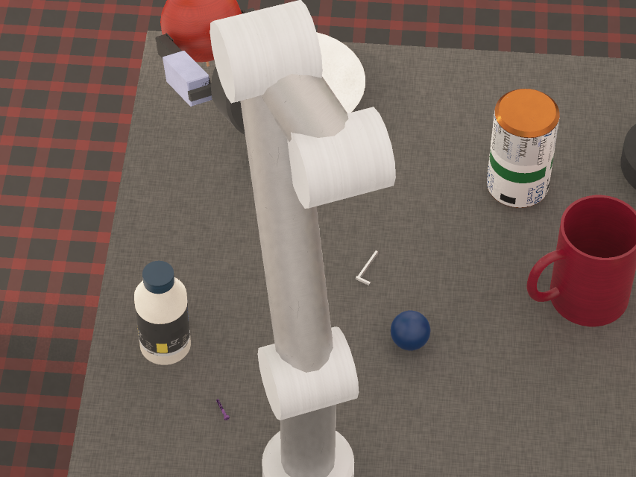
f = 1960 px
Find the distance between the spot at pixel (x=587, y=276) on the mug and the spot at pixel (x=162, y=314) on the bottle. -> ~42cm
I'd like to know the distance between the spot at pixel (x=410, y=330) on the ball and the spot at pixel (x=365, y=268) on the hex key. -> ~11cm
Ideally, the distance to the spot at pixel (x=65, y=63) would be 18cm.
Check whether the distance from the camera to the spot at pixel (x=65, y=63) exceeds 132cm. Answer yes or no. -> yes
